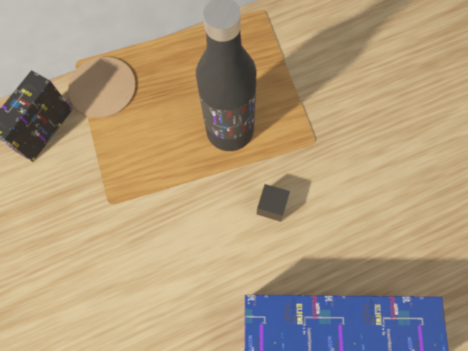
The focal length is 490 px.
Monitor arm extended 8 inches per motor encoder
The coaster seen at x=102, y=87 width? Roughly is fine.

3 inches

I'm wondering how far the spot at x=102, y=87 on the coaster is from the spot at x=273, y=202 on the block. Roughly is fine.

11 inches

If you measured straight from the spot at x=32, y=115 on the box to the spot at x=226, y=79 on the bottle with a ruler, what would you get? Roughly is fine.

10 inches

